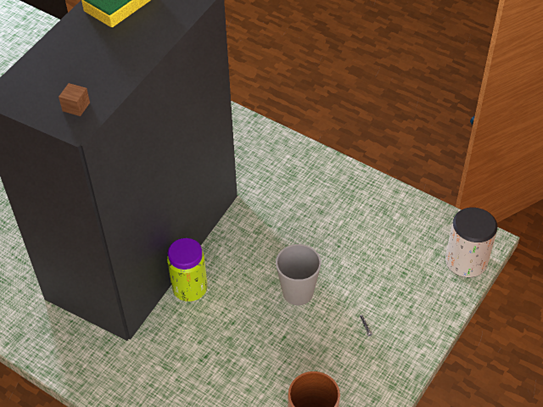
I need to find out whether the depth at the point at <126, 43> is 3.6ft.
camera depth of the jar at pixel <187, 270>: 5.1ft.
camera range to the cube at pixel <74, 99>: 4.1ft.
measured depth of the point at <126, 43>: 4.4ft.
